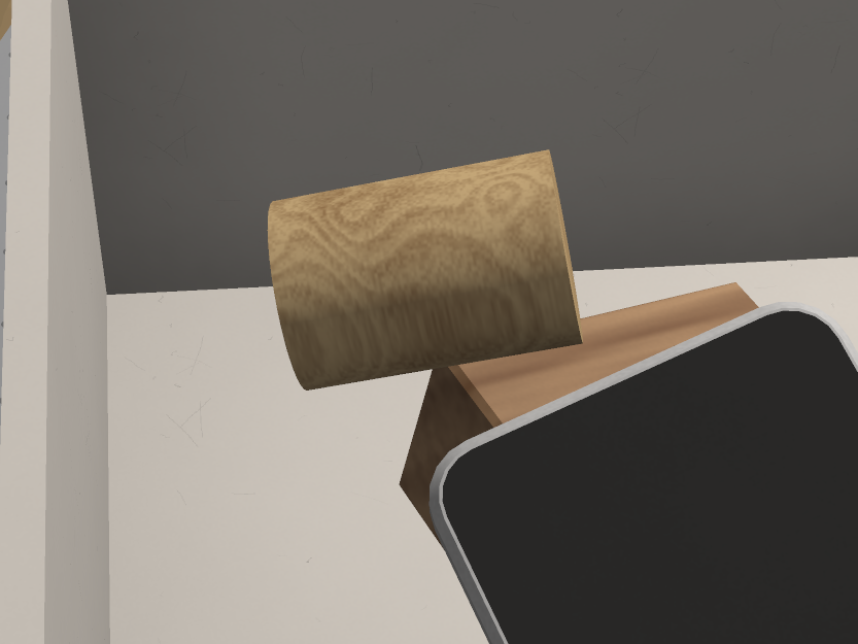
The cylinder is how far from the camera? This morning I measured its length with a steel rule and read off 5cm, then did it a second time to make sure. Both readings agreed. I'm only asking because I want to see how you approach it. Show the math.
True size = 5.0 cm (from the question)
Endpoints: (275, 297), (568, 246)
Size in pixels = √((568 - 275)² + (297 - 246)²) = 297 px
Focal length ≈ 2010 px
Depth = focal length · true size / size in pixels = 2010 · 5.0 / 297 = 33.8 cm
